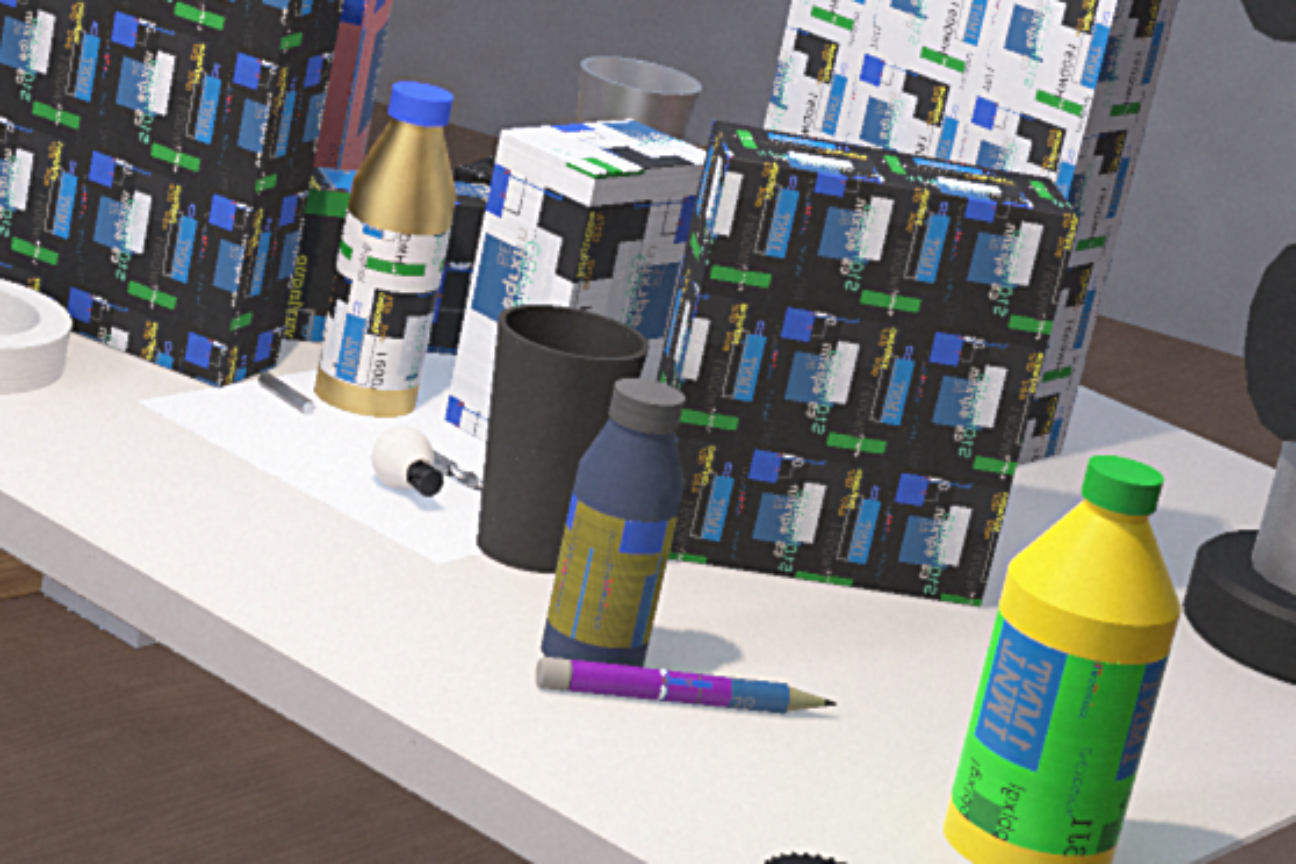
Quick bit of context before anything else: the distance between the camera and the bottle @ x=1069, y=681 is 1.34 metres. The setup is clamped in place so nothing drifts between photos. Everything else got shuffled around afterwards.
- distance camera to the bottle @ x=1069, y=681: 1.34 metres
